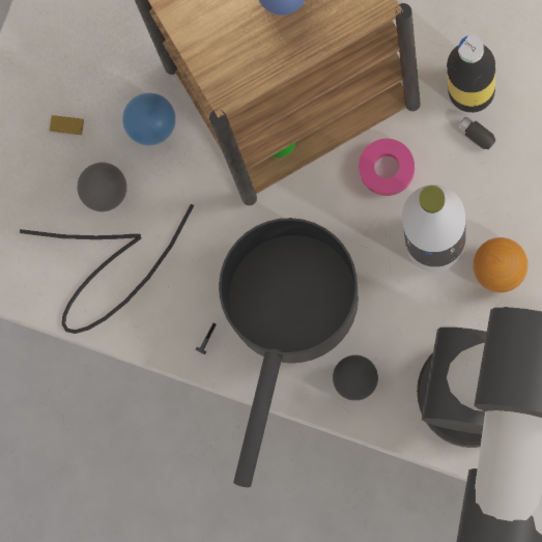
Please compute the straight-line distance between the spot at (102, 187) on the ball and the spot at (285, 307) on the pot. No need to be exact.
approximately 27 centimeters
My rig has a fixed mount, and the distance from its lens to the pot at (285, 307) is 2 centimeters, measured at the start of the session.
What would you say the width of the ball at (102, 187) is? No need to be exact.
approximately 6 centimeters
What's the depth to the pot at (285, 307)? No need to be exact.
I think there's been a mix-up: it looks like 396 centimeters, not 2 centimeters.
